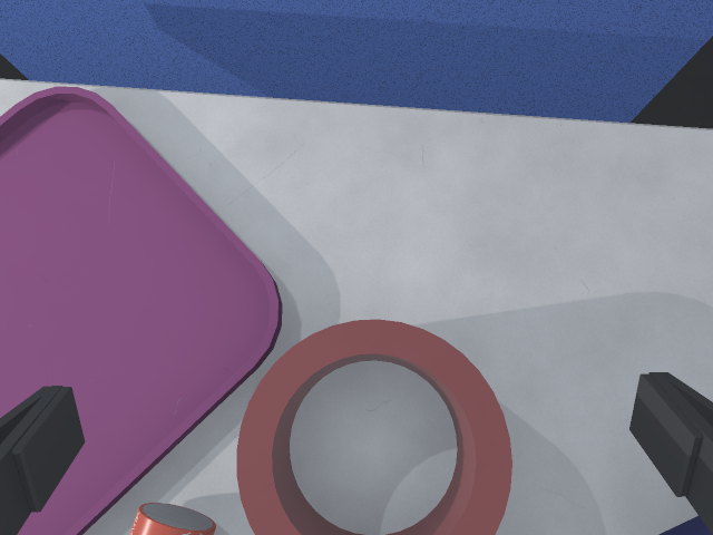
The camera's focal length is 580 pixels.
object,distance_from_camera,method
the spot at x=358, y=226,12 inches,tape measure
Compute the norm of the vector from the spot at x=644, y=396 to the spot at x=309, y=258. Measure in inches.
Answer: 8.2
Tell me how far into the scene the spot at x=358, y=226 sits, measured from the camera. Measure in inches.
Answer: 12
